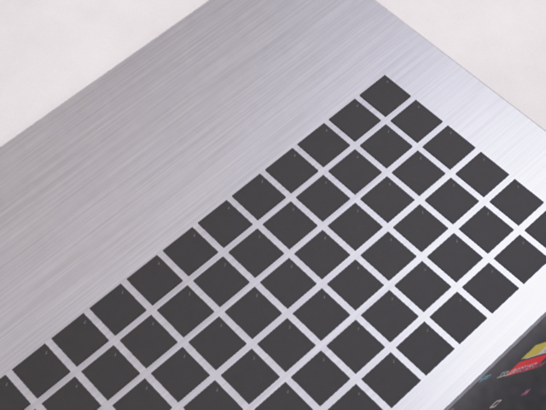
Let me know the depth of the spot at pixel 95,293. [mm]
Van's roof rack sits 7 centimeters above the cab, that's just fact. 455 millimeters
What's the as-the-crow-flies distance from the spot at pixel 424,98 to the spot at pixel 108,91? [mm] 140 millimeters
